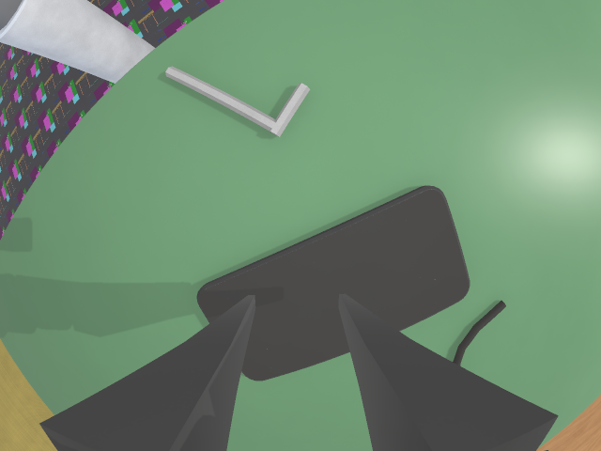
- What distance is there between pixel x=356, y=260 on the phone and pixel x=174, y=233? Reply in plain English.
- approx 110 mm
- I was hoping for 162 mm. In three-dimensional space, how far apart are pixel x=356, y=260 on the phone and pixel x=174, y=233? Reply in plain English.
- About 110 mm, straight-line.
